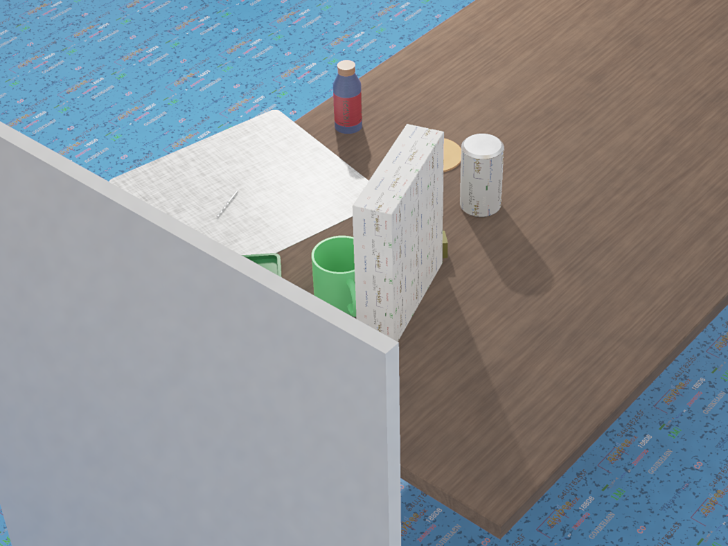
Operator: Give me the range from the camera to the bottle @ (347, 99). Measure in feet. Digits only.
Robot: 8
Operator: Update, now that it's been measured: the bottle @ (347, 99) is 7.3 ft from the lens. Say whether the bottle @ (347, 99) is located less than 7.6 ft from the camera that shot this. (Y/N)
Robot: Y.
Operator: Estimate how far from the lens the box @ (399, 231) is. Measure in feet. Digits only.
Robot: 5.9
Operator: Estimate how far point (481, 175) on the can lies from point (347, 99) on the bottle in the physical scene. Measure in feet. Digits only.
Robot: 1
